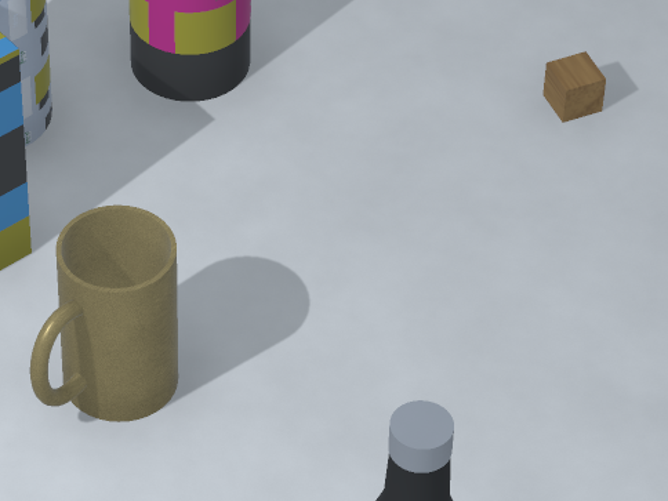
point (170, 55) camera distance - 188 cm.
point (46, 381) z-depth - 166 cm.
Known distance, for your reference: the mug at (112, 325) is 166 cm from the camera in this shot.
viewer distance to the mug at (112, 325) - 166 cm.
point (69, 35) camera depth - 194 cm.
